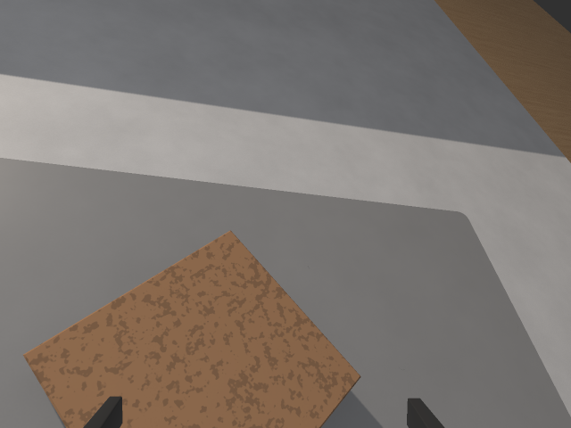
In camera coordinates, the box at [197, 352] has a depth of 17.7 cm.
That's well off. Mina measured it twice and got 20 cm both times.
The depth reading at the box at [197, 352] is 20 cm.
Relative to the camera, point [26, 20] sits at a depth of 34.7 cm.
